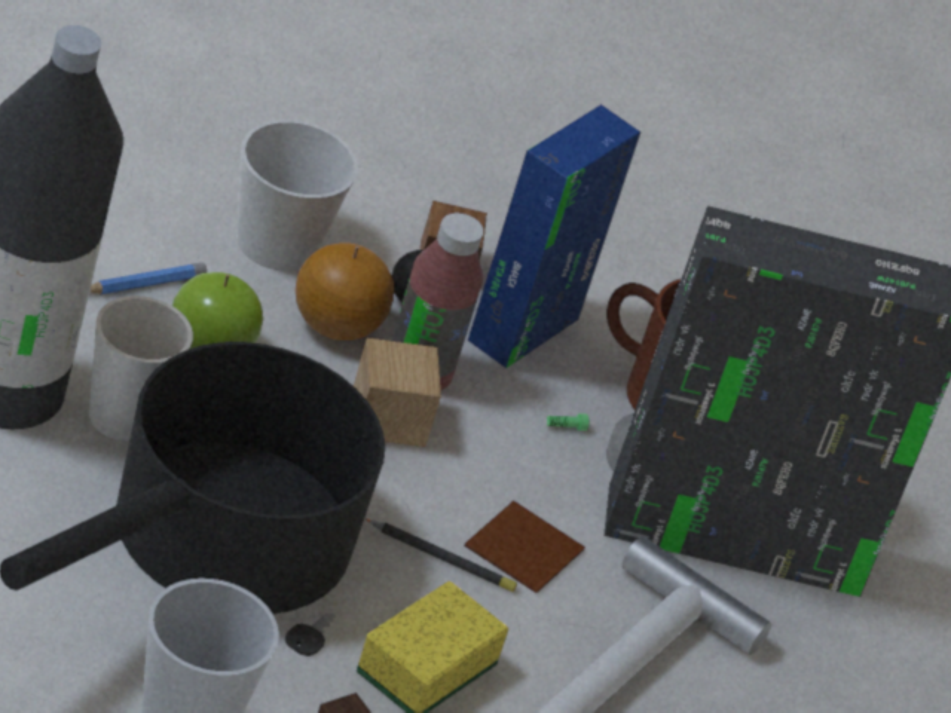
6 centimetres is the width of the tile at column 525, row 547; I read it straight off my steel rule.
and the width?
6 centimetres
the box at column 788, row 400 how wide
19 centimetres
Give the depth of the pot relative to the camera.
296 centimetres
